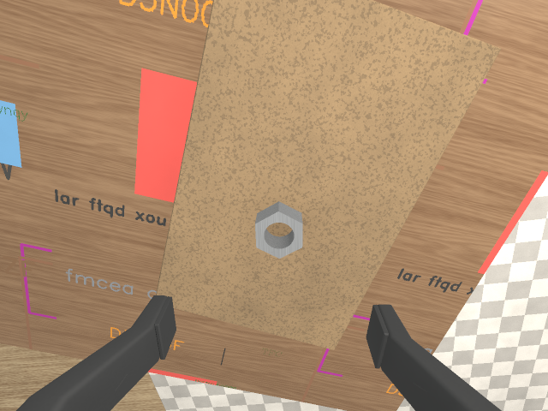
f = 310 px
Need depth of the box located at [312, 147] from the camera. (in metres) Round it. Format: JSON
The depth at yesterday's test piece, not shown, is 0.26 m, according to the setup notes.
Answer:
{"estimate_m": 0.2}
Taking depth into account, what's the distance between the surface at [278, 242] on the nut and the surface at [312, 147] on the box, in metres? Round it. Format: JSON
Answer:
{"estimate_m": 0.07}
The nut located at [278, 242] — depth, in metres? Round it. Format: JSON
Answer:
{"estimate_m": 0.22}
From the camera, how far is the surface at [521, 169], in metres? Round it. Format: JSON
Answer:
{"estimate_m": 0.24}
